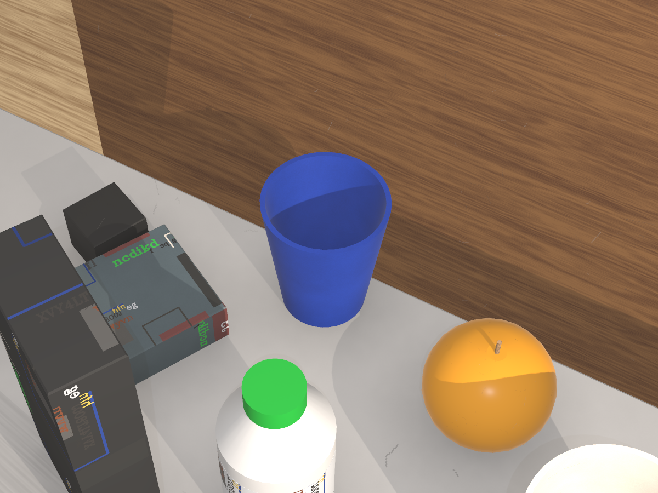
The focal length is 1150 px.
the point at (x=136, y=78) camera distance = 113 cm
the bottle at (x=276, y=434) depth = 53.3 cm
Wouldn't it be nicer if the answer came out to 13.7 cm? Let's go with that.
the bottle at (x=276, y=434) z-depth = 53.3 cm
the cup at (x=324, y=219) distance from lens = 70.4 cm
